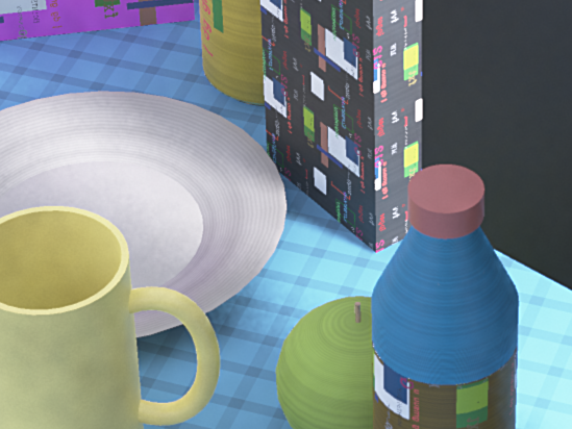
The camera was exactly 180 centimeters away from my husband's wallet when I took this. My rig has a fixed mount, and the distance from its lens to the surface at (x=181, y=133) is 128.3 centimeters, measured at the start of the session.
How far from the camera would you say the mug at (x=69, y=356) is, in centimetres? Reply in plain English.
The mug at (x=69, y=356) has a depth from the camera of 107.3 centimeters.

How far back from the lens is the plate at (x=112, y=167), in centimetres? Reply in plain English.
The camera is separated from the plate at (x=112, y=167) by 127.8 centimeters.

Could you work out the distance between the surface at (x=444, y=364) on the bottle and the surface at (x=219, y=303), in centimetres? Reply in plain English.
In the real scene, the surface at (x=444, y=364) on the bottle and the surface at (x=219, y=303) are separated by 19.3 centimeters, point to point.

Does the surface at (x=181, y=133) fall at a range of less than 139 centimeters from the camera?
Yes.

